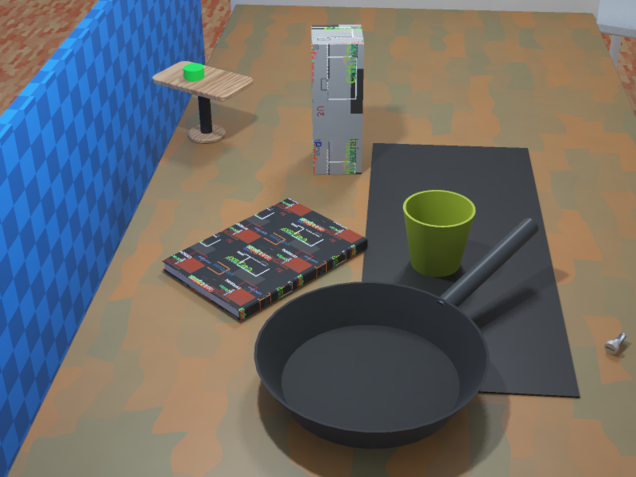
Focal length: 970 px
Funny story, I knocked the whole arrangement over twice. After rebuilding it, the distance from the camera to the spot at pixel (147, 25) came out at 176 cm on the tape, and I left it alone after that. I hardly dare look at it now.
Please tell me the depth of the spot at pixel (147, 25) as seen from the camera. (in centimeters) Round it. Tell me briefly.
It's 176 cm, as stated.
